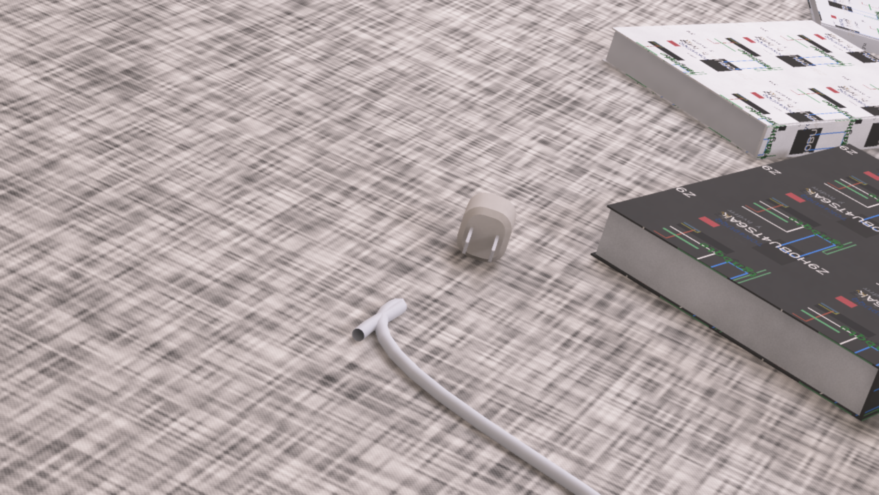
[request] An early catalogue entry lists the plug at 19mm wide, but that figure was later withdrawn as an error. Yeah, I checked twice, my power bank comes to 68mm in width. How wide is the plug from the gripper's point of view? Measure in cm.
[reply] 2.4
